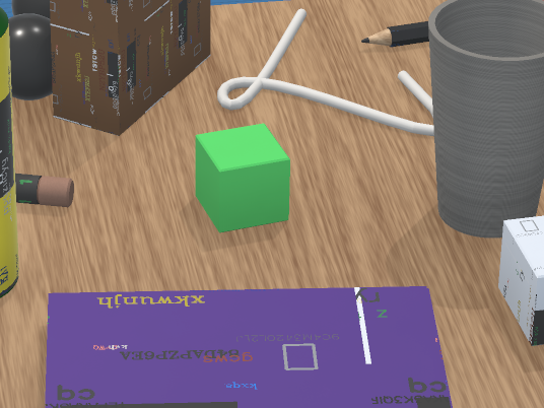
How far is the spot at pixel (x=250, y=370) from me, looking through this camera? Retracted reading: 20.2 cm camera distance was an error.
103.2 cm
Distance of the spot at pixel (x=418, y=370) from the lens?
103.4 cm
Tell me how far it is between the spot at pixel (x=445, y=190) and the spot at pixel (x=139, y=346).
17.9 cm
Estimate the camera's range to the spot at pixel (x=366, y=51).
129.3 cm
